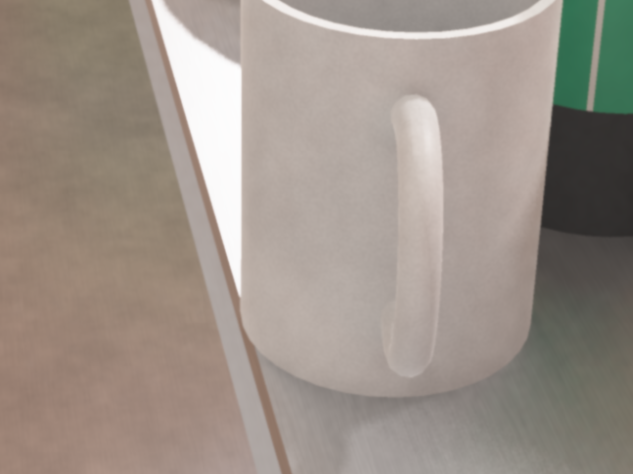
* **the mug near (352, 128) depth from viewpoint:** 438 millimeters.
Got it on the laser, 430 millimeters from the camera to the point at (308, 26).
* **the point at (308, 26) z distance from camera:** 430 millimeters.
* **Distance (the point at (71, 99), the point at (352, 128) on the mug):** 1614 millimeters.
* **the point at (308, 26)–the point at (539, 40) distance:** 55 millimeters.
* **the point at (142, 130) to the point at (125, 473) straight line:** 556 millimeters.
